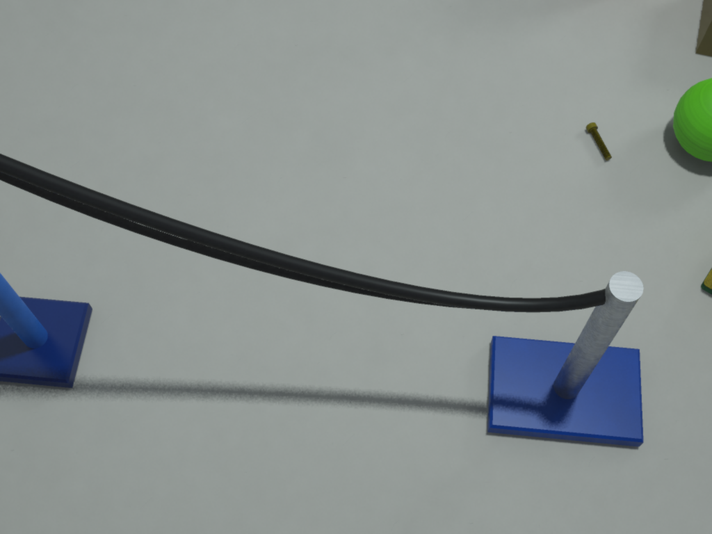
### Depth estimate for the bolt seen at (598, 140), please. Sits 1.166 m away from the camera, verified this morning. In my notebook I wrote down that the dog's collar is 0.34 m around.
1.166 m.

